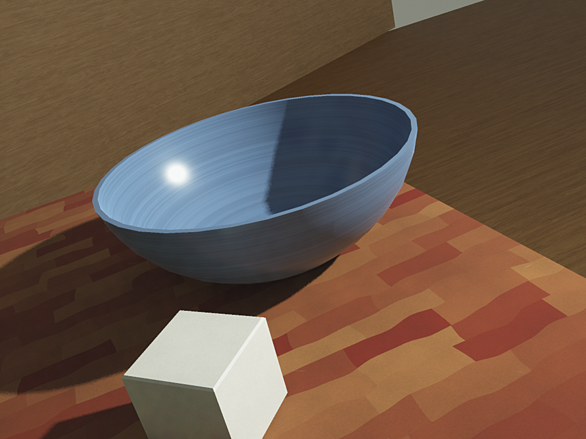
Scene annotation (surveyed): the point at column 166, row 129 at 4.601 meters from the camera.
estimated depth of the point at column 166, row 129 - 4.601 meters
